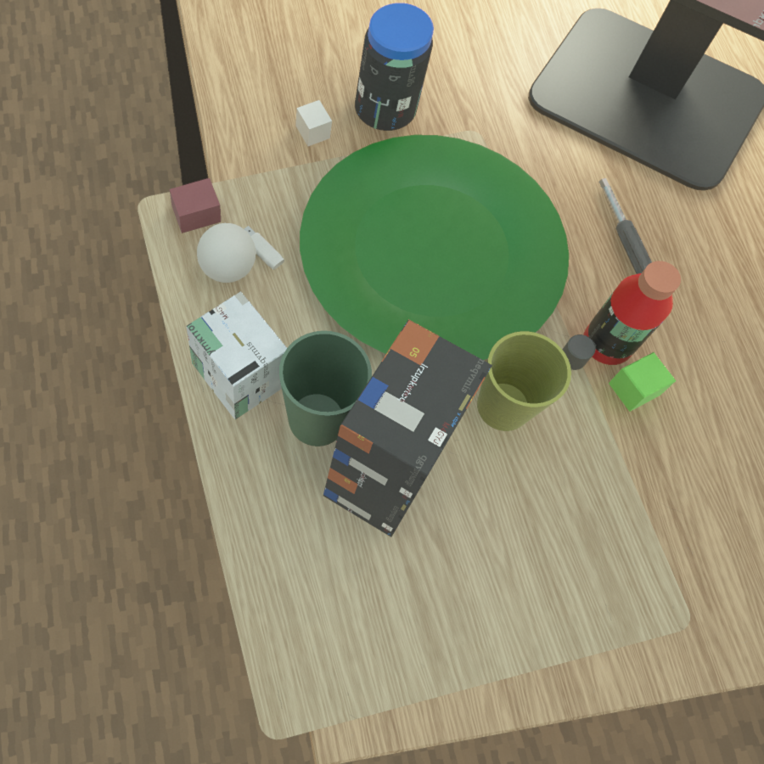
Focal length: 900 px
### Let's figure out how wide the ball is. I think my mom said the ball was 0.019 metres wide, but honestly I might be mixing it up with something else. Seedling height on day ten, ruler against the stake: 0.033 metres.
0.054 metres.

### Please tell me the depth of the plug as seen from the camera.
0.889 metres.

